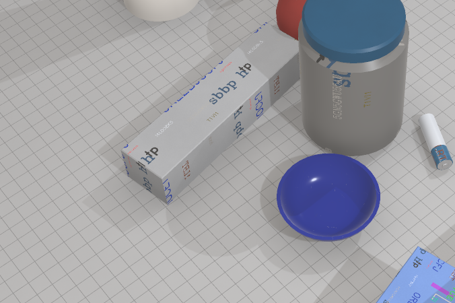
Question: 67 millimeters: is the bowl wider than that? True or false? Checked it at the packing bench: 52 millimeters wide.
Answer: false

